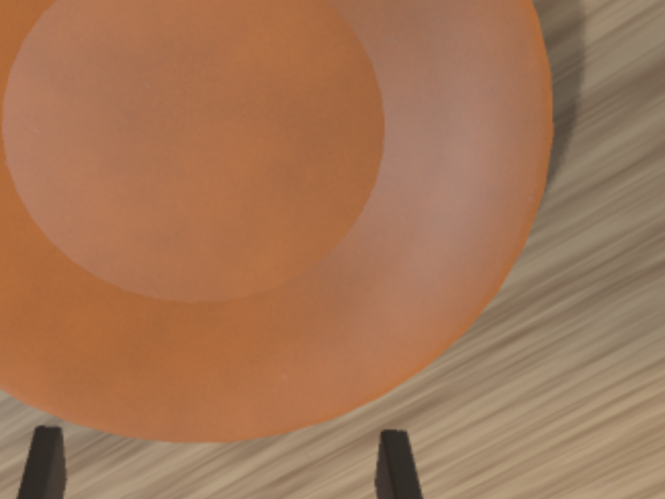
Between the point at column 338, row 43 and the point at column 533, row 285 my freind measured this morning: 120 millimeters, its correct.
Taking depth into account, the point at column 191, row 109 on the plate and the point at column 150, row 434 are 121 millimeters apart.
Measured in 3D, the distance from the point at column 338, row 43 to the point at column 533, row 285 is 120 millimeters.
